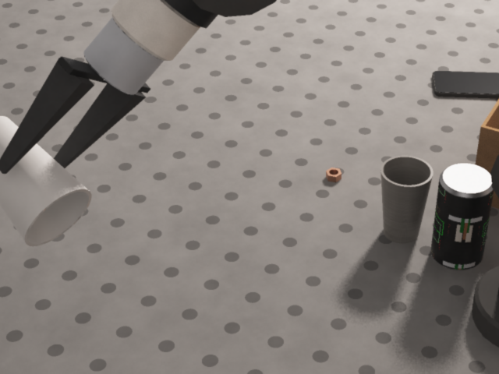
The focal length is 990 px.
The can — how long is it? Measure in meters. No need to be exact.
0.13

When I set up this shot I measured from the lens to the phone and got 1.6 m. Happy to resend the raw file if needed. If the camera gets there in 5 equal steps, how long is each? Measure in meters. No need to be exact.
0.32

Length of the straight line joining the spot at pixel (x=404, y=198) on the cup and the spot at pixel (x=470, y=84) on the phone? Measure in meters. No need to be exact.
0.42

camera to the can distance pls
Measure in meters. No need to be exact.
1.2

